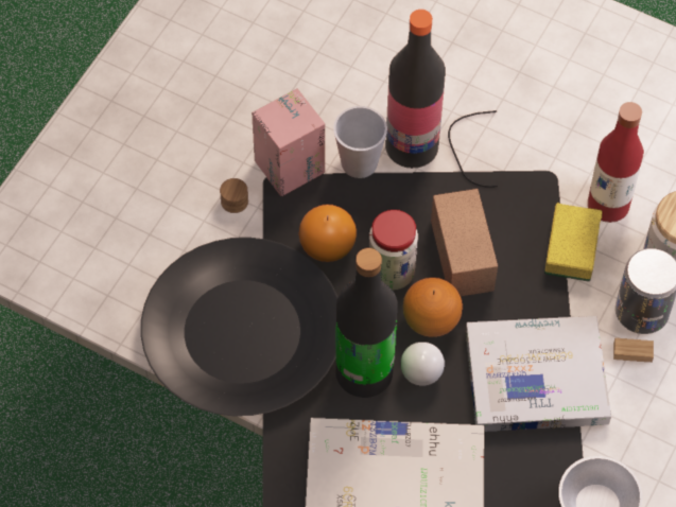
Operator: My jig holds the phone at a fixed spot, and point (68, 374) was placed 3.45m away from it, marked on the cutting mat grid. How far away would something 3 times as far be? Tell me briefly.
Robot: That comes to 10.35m.
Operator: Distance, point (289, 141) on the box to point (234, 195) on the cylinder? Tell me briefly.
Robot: I get 0.12m.
